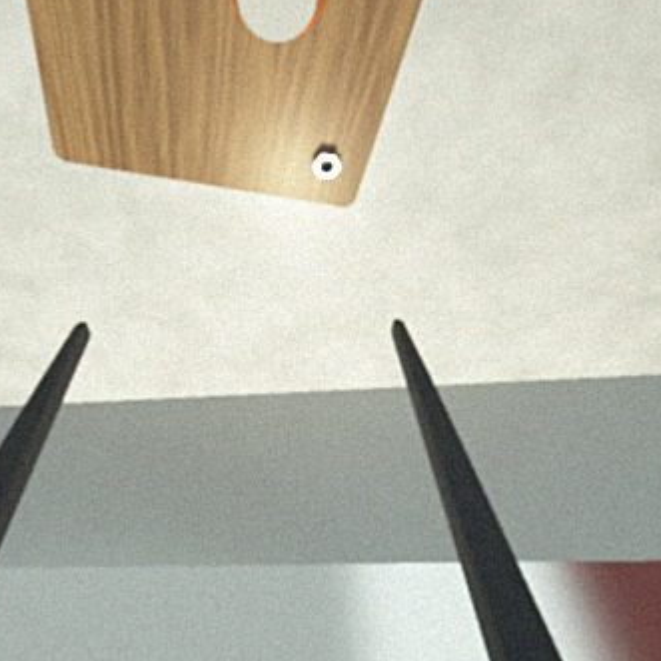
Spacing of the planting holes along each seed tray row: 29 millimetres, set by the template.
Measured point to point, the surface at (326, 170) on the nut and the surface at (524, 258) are 219 millimetres apart.
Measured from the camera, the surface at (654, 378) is 2259 millimetres away.
